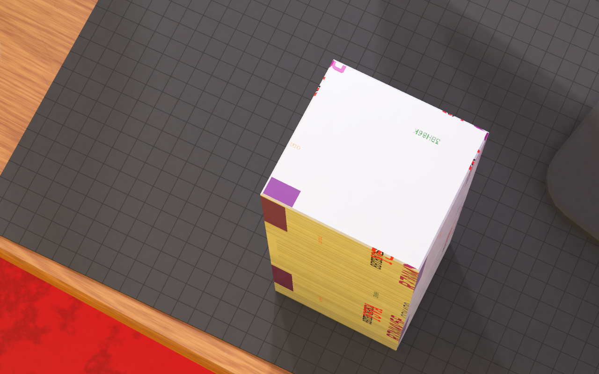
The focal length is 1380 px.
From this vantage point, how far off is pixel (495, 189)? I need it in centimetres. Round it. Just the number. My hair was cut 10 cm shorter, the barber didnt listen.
77

